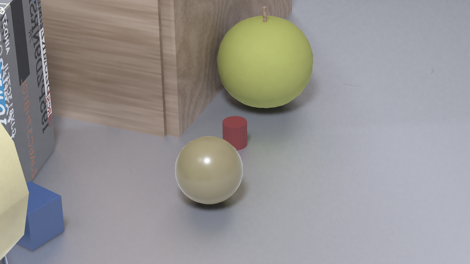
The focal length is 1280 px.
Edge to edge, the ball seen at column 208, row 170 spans 39 millimetres.
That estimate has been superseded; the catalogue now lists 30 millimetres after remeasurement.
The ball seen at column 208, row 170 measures 30 millimetres across.
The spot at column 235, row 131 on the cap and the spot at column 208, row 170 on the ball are 58 millimetres apart.
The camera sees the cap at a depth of 617 millimetres.
